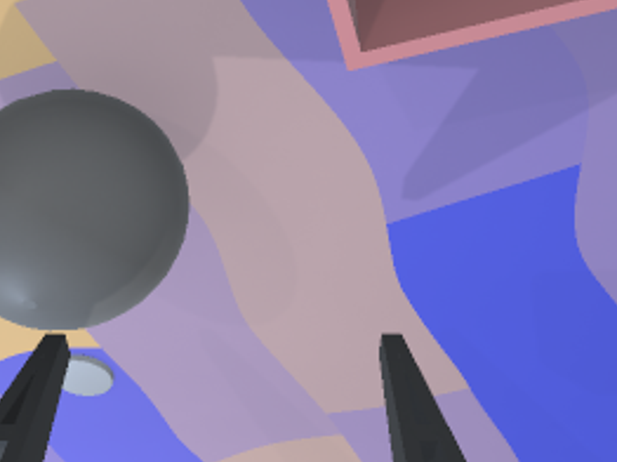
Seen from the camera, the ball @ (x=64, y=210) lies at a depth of 10 cm.
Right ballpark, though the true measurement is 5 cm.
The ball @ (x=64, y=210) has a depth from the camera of 5 cm.
